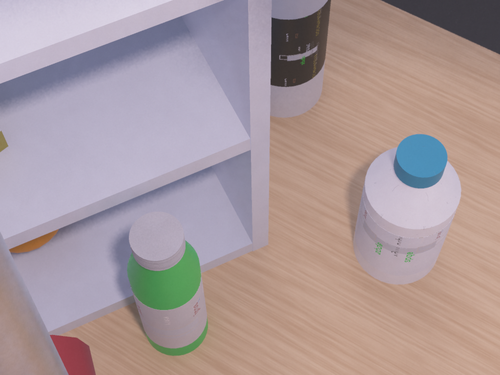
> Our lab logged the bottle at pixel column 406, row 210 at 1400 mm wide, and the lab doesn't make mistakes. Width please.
That 1400 mm doesn't fit this picture. I'd estimate 58 mm.
